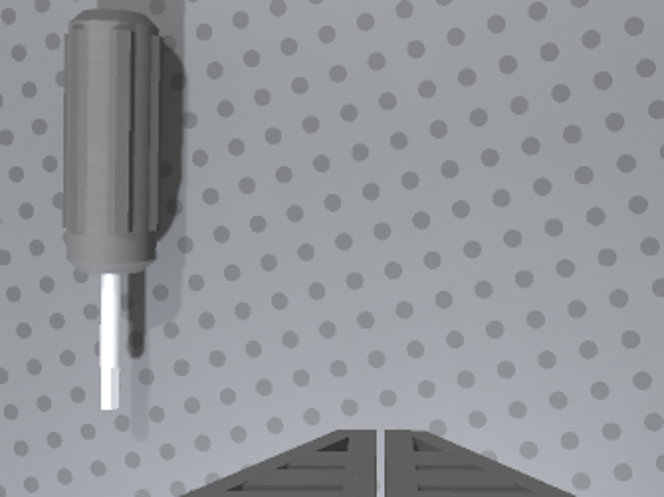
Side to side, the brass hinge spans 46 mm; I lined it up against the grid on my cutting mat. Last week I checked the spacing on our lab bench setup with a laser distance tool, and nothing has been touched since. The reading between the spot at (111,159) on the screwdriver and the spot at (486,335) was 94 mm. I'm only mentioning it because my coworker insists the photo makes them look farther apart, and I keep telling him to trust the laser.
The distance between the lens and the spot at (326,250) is 216 mm.
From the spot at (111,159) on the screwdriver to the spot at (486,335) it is 94 mm.
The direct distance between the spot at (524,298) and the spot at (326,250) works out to 48 mm.
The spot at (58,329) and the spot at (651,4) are 163 mm apart.
